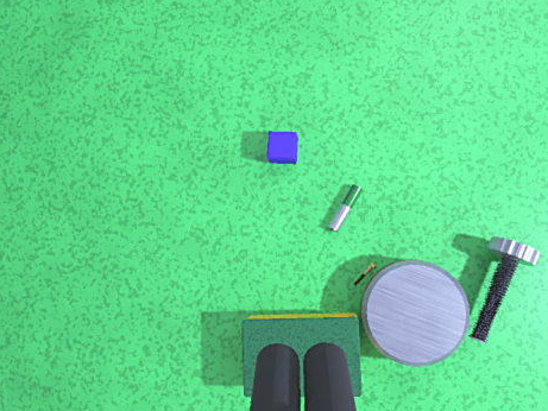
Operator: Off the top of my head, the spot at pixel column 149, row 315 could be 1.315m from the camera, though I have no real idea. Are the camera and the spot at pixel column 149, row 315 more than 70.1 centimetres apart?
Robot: No.
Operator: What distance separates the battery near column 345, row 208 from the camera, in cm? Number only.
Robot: 41.5
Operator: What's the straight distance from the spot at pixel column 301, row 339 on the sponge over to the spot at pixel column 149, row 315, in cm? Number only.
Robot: 14.9
